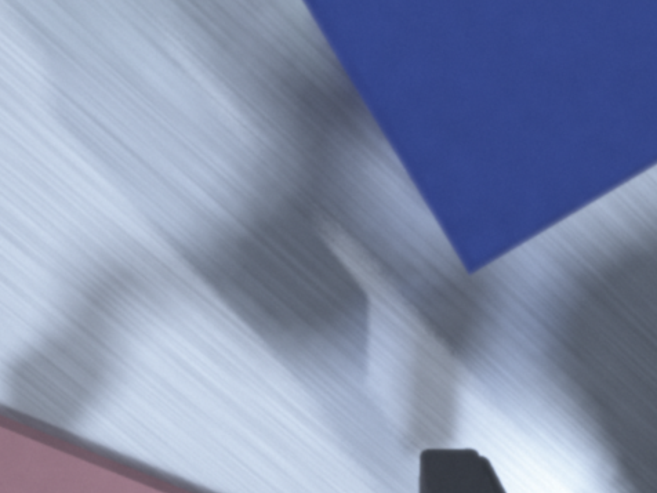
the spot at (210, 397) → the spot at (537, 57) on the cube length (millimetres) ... 85
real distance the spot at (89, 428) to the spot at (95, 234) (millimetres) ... 37
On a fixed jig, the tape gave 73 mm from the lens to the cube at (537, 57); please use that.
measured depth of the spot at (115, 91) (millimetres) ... 118
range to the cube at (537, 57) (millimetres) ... 73
